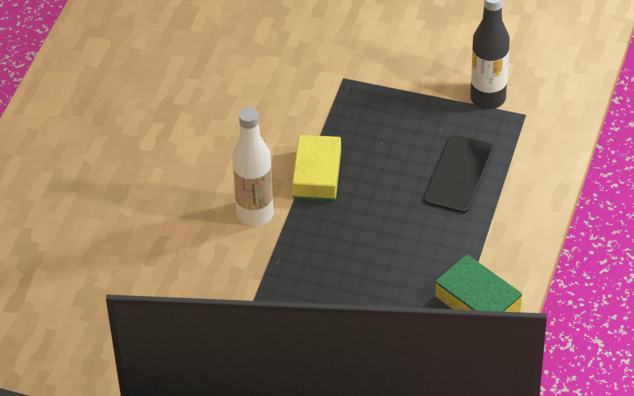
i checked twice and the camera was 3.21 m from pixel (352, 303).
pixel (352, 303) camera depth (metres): 3.21
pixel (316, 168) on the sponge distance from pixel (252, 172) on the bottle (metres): 0.15
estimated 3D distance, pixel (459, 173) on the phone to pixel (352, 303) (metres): 0.3
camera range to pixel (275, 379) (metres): 2.8
